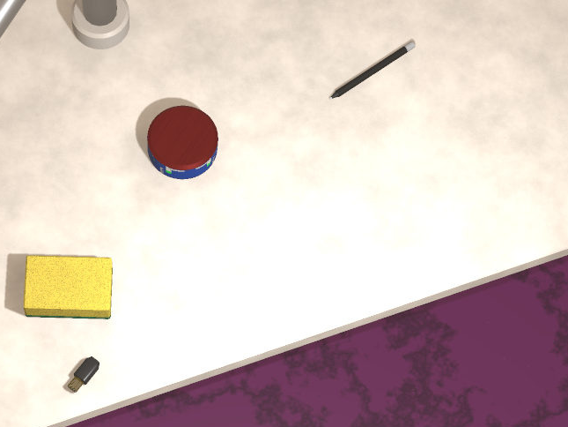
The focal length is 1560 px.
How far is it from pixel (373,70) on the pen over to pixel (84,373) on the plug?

Roughly 0.53 m in a straight line.

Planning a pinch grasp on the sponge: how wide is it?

0.07 m or so.

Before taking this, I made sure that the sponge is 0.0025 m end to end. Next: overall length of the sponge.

0.0025 m can't be right. It looks like about 0.1 m.

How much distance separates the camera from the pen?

Roughly 1.92 m from the viewpoint.

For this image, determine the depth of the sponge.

Roughly 1.8 m.

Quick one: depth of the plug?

Close to 1.79 m.

